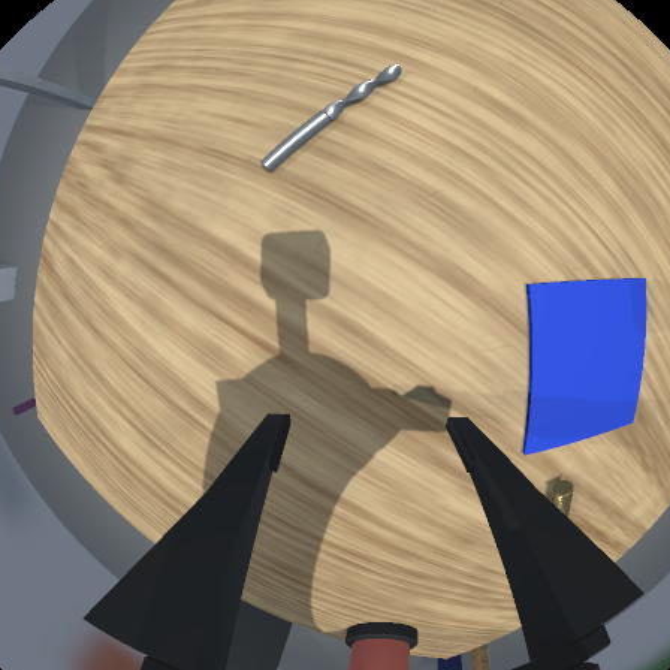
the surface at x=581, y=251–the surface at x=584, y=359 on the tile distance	6.2cm
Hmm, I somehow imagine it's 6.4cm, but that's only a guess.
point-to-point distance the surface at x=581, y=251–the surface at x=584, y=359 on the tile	6.2cm
